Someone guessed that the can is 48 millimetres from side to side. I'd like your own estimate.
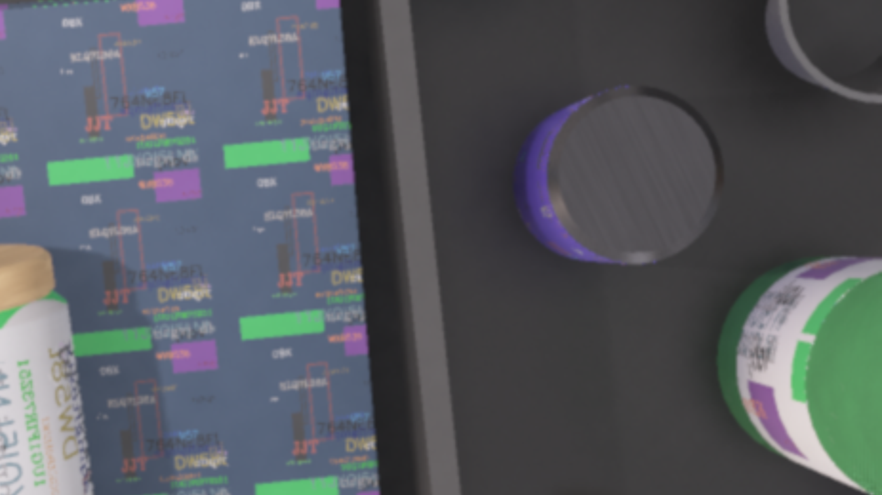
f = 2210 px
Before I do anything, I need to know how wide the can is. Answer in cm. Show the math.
Depth ≈ 81.8 cm
Endpoints: (618, 88), (618, 261)
Apparent size = 261 − 88 = 173 px
Physical size = depth × apparent size / focal length = 81.8 × 173 / 2210 = 6.4 cm
